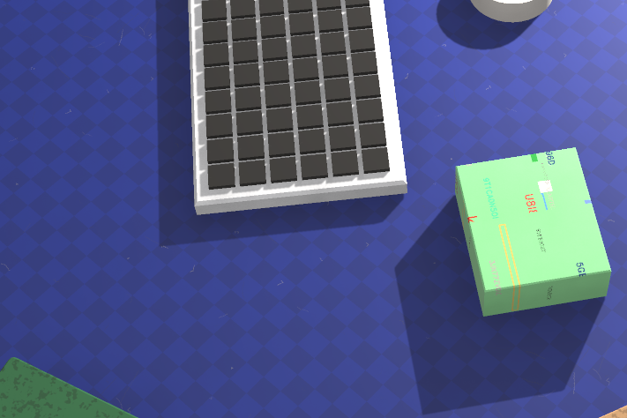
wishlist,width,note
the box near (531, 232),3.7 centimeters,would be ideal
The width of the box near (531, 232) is 7.6 centimeters.
